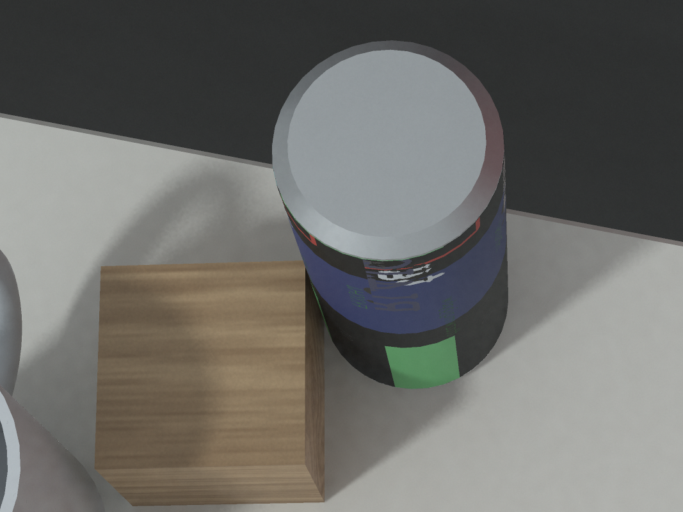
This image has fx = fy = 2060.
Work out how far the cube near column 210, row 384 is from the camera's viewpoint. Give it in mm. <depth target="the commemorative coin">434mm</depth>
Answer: Maybe 533mm.
